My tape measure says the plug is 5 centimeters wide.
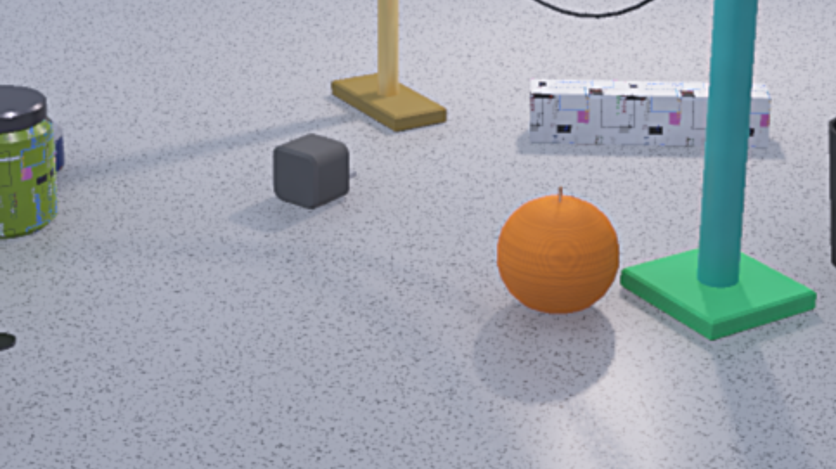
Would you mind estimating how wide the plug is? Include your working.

Actual span ≈ 5.0 cm (as stated)
So the width is 5.0 cm.
